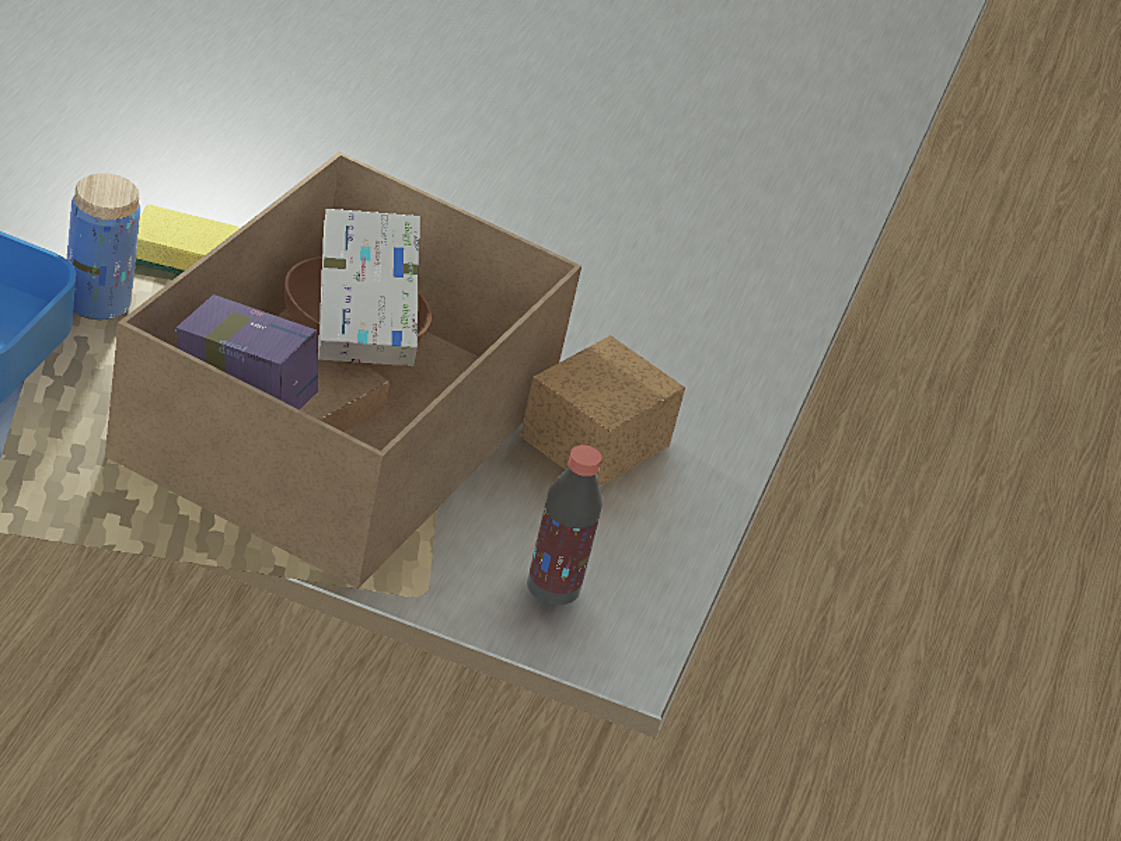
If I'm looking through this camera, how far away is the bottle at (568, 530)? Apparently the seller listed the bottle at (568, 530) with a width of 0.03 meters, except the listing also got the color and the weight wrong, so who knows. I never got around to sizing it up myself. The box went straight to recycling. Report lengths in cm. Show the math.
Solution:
Actual size ≈ 5.1 cm
Edges: (543, 518), (594, 531)
Size in the image = √((594 - 543)² + (531 - 518)²) = 53 px
Focal length ≈ 2660 px
Depth = focal length · actual size / size in the image = 2660 · 5.1 / 53 = 256.0 cm
